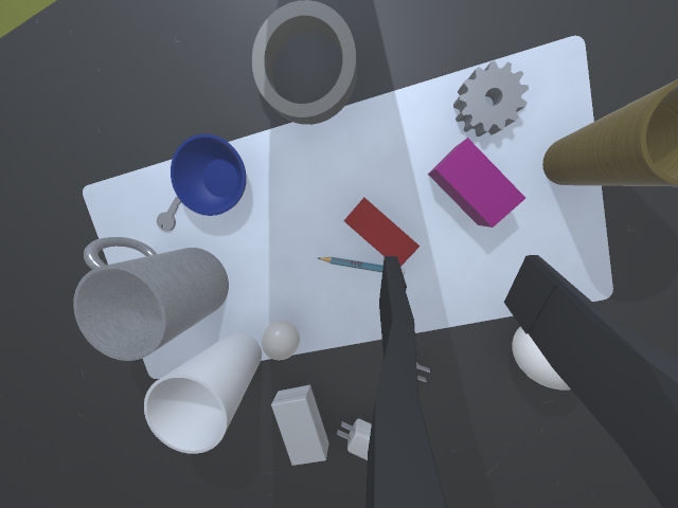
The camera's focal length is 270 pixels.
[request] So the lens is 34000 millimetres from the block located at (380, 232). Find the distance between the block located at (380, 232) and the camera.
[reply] It looks closer to 282 millimetres, so I'd double-check that 34000 millimetres.
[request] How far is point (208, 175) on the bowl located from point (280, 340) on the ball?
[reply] Approximately 200 millimetres.
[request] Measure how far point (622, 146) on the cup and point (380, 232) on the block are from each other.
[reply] Approximately 181 millimetres.
